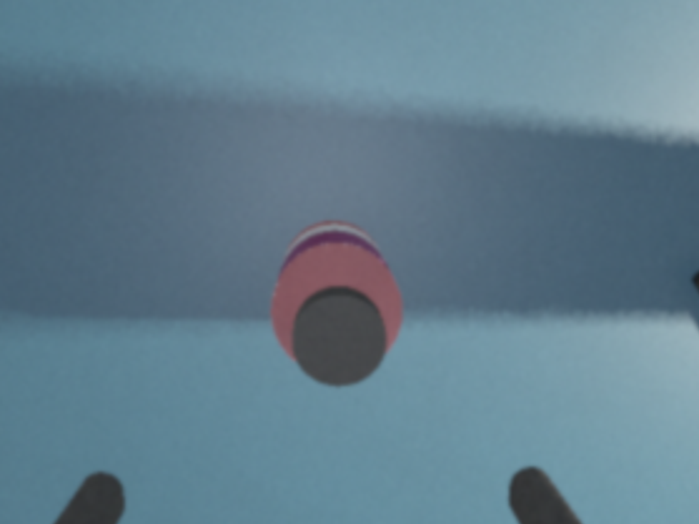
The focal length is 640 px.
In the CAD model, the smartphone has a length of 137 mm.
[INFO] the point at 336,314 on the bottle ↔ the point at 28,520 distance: 240 mm
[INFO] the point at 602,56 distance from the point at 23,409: 313 mm
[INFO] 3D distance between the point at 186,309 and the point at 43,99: 107 mm
